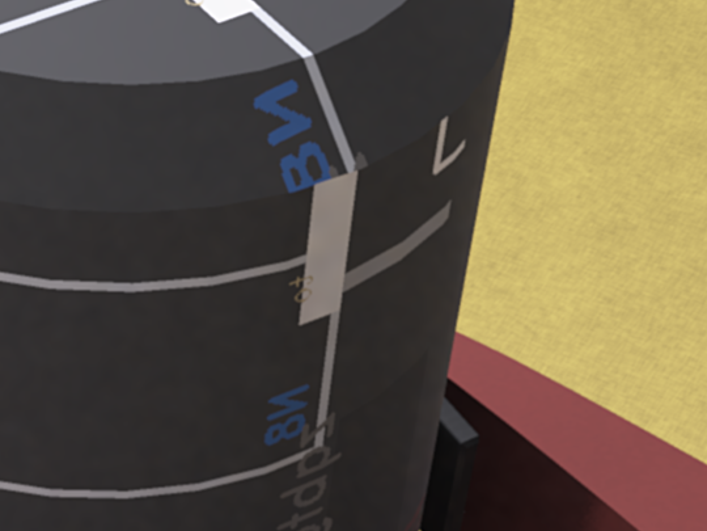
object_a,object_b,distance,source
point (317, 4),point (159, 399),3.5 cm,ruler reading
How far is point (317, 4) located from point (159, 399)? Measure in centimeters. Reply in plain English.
I get 3.5 cm.
